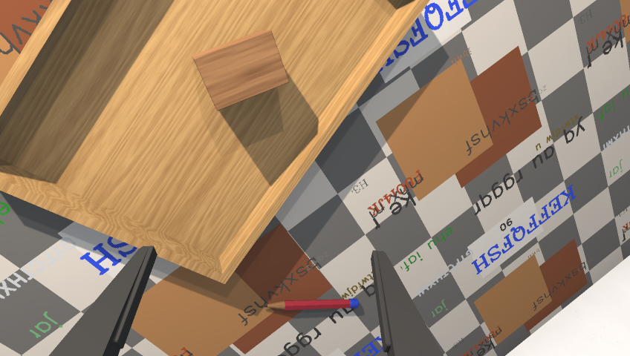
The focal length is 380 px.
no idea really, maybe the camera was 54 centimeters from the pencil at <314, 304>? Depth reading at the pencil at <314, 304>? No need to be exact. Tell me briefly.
Approximately 38 centimeters.
